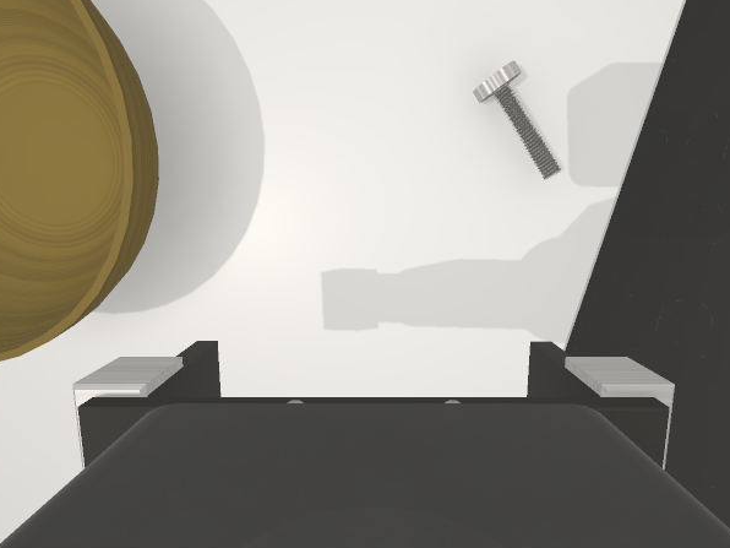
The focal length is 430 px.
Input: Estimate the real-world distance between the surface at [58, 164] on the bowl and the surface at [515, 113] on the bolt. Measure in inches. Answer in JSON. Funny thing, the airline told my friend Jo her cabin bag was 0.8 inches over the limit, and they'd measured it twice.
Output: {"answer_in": 8.2}
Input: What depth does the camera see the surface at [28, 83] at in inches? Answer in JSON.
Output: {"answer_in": 7.9}
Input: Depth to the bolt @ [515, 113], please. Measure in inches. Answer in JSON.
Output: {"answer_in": 6.9}
